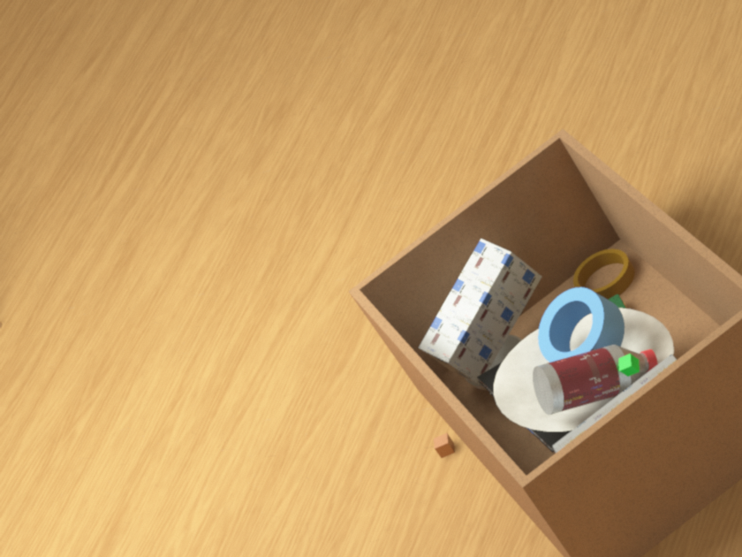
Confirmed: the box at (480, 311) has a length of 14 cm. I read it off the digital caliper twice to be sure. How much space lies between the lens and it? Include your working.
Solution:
Actual size = 14.0 cm (as stated)
Edges: (448, 368), (513, 254)
Size in pixels = √((513 - 448)² + (368 - 254)²) = 131 px
Focal length ≈ 2430 px
Distance from the camera = focal length · actual size / size in pixels = 2430 · 14.0 / 131 = 259.7 cm
